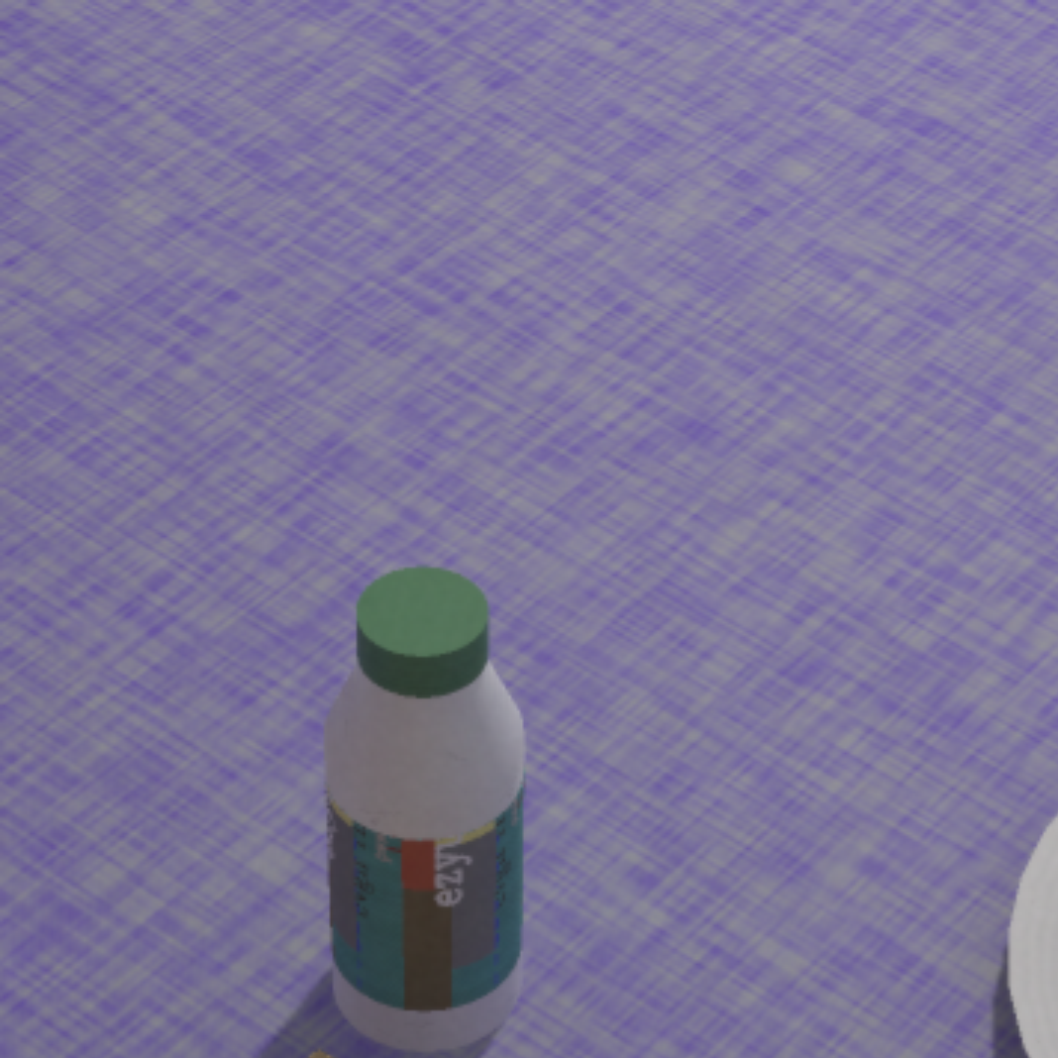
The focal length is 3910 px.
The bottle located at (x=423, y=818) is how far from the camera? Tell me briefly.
Depth: 35.5 in.

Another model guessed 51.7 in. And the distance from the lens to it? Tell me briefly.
35.5 in from the camera.

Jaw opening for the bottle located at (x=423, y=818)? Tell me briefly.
I'd say 1.8 in.

